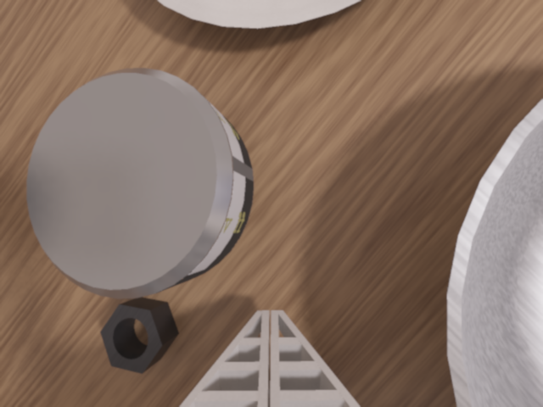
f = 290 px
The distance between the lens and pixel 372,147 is 12 cm.
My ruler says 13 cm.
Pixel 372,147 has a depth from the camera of 13 cm.
